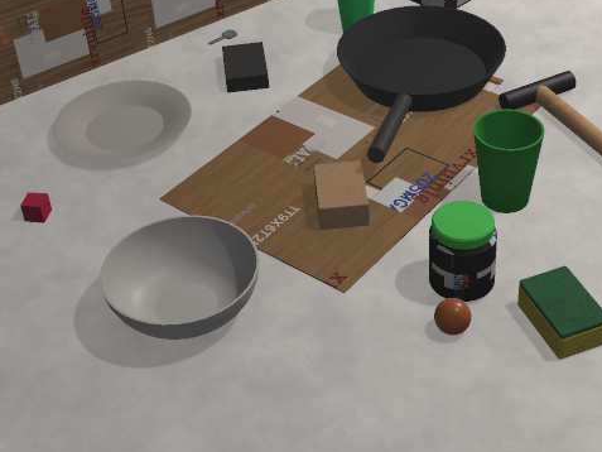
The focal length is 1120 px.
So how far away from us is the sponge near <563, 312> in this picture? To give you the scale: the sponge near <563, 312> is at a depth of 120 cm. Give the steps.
Distance = 120.0 cm (as stated)
There's nothing to calculate: the depth is 120.0 cm.
